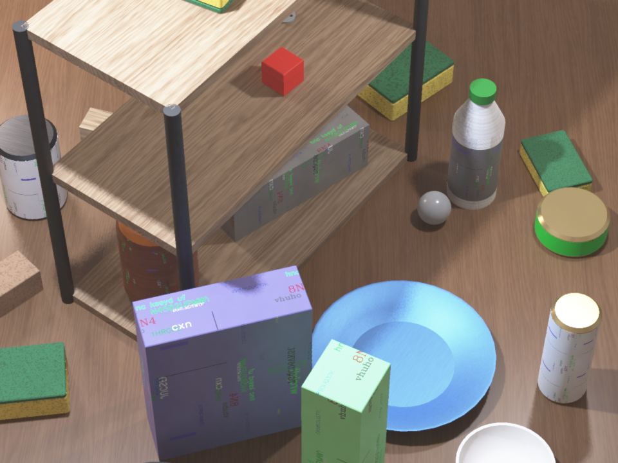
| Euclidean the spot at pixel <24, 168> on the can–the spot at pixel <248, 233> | 0.27 meters. |
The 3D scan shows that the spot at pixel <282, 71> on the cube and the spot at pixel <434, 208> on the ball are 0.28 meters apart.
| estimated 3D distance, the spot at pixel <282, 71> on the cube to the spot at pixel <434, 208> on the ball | 0.28 meters. |
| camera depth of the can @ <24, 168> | 1.92 meters. |
